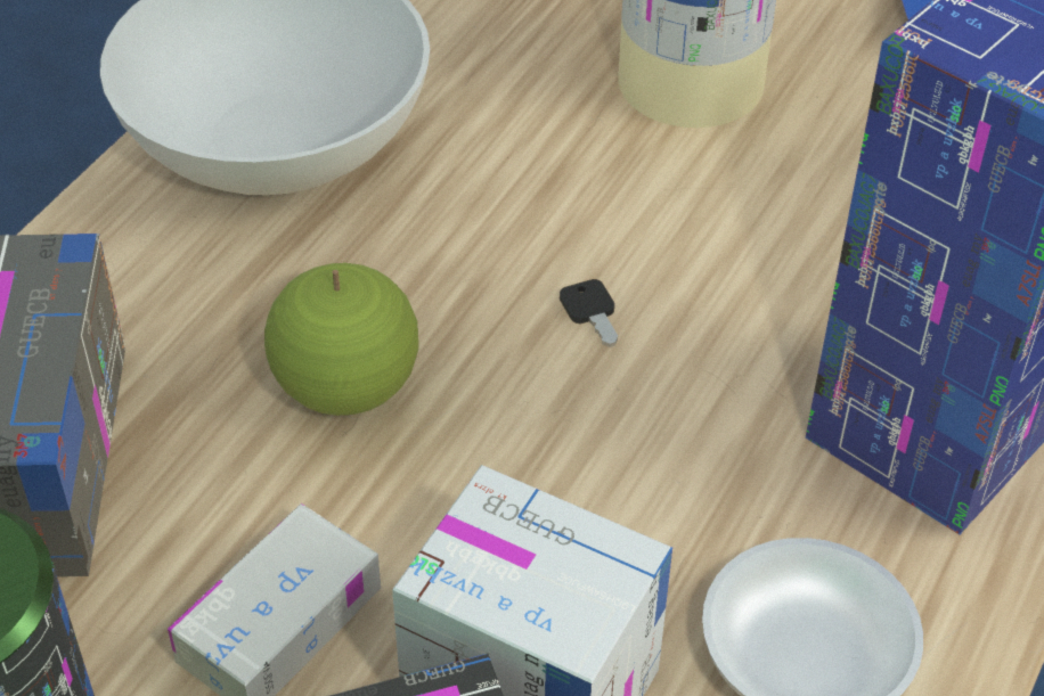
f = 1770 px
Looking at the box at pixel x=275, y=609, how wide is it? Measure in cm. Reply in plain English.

roughly 5 cm

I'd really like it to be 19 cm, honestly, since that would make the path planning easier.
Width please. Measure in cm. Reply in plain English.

Looks like 5 cm.

